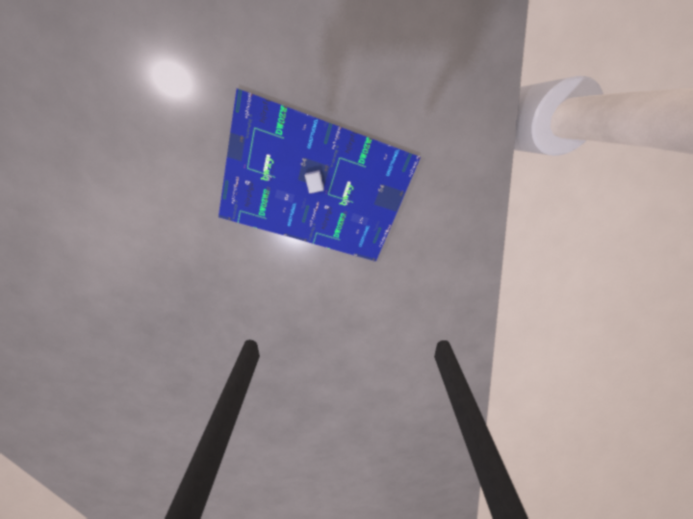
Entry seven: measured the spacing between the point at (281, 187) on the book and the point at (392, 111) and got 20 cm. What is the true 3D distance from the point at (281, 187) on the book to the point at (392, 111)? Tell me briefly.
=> Based on your figure, 20 cm.
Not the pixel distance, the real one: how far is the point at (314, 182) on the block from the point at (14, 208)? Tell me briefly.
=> Straight line: 47.2 cm.
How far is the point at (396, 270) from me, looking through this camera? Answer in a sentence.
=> That's 51.7 cm.
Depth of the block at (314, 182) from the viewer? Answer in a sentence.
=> That's 40.4 cm.
